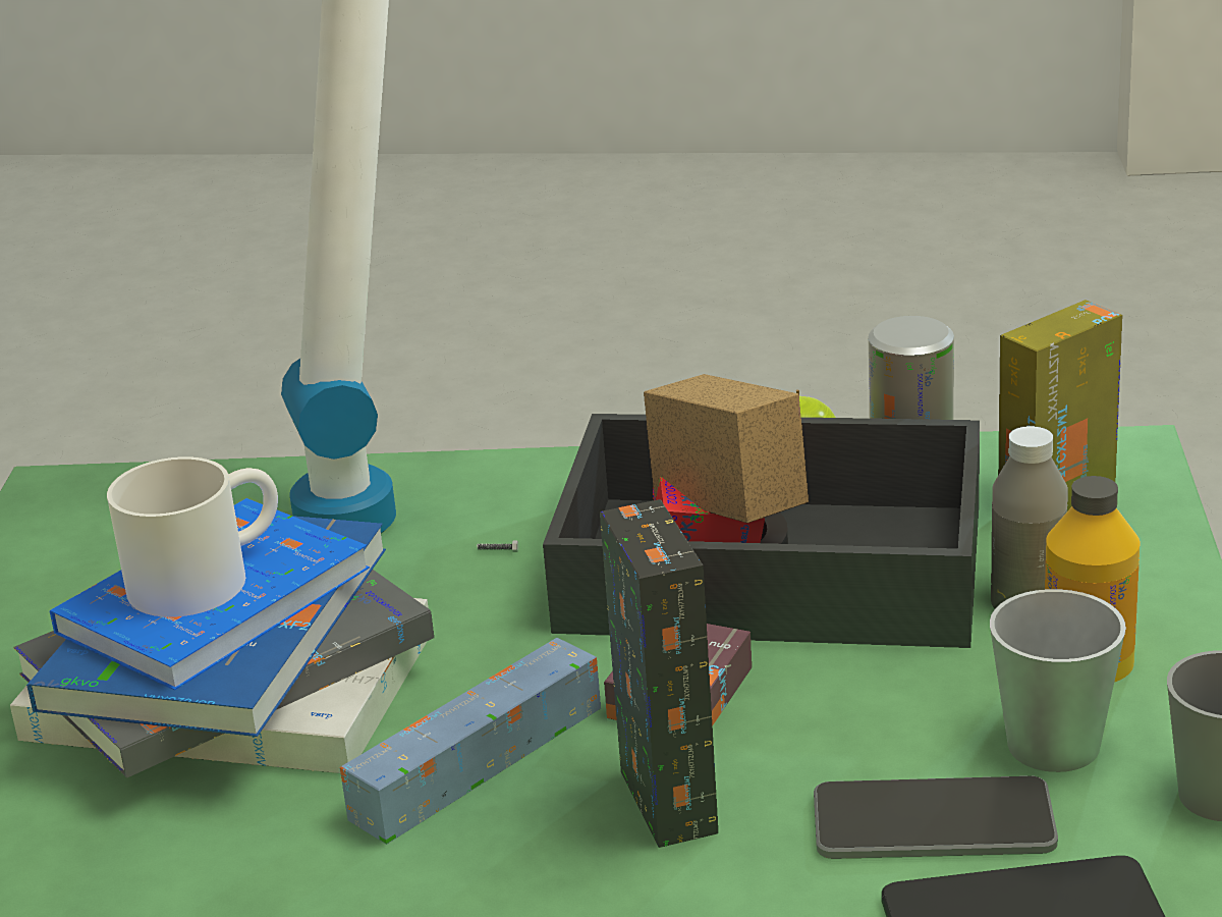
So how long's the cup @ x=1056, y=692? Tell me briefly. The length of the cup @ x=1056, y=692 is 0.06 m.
The true length of the cup @ x=1056, y=692, not its pixel size, is 0.06 m.
